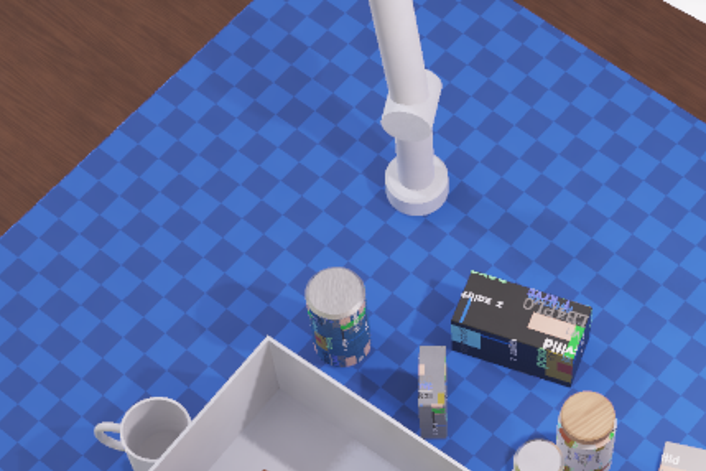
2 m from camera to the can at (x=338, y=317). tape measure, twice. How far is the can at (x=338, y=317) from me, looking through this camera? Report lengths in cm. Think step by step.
Distance ≈ 200.0 cm, as given
No estimate is needed, so the answer is 200.0 cm.
